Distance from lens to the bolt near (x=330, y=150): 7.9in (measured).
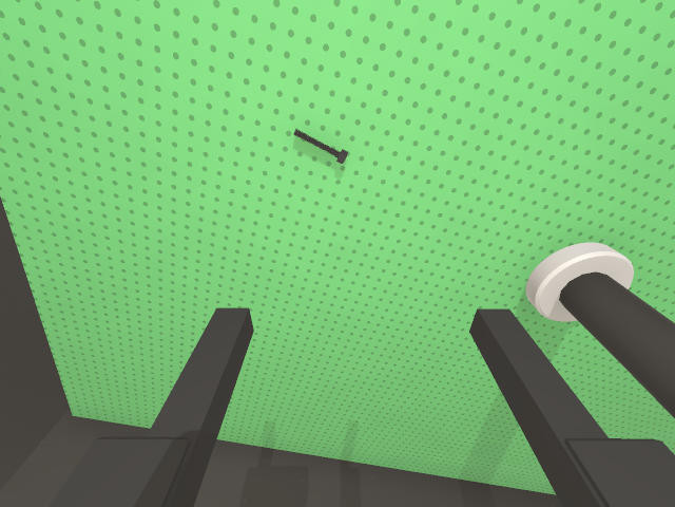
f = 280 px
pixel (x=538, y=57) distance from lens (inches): 6.9
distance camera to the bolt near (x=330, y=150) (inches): 7.9
